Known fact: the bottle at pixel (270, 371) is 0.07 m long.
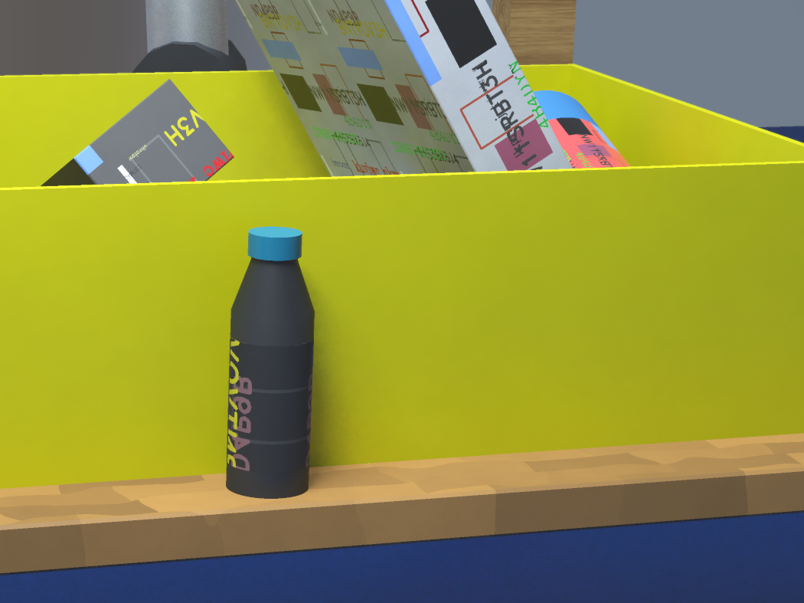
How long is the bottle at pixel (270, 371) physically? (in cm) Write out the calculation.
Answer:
Actual span ~ 7.0 cm, as given
No estimate is needed, so the answer is 7.0 cm.
